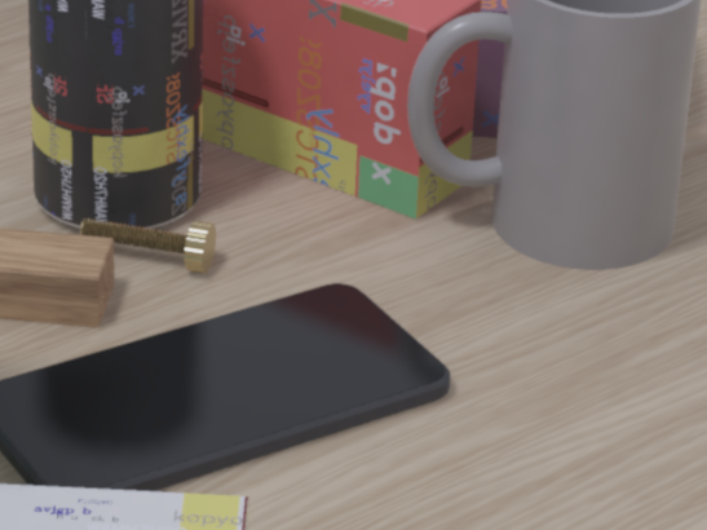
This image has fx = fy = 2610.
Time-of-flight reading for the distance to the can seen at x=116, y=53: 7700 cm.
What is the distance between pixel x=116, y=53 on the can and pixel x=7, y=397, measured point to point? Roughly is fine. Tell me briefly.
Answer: Just about 14 cm.
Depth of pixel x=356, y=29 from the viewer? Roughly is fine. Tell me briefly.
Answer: I'd say 100 cm.
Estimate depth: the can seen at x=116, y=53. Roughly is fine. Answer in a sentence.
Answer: Roughly 96 cm. The 7700 cm figure must have the wrong number or unit.
